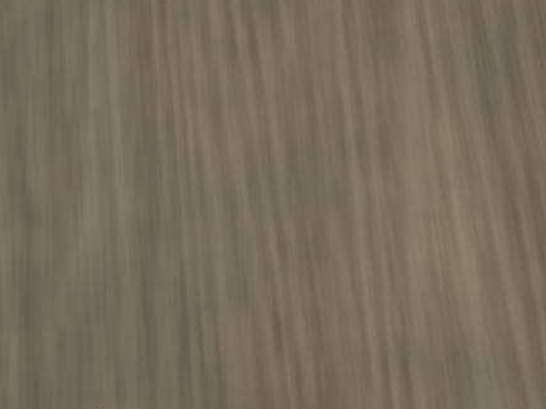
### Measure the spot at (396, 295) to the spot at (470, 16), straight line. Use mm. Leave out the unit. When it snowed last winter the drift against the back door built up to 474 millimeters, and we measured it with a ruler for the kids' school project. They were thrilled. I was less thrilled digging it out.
132

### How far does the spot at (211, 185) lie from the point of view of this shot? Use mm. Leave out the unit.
305

